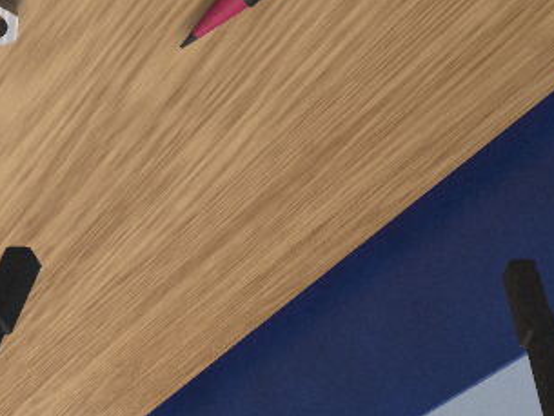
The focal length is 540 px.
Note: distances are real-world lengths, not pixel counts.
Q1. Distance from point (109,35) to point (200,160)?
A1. Taking depth into account, point (200,160) and point (109,35) are 92 millimetres apart.

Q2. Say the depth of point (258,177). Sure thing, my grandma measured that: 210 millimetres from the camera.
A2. In camera coordinates, point (258,177) has a depth of 210 millimetres.

